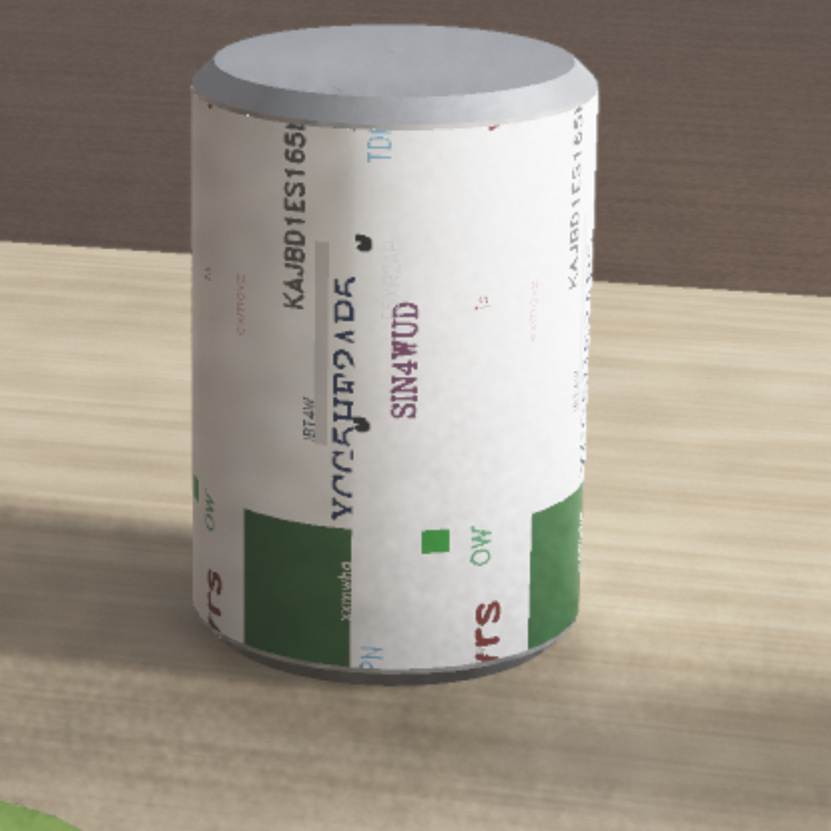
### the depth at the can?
58 centimeters

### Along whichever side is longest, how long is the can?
12.5 centimeters

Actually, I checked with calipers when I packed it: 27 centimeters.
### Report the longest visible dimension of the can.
27 centimeters

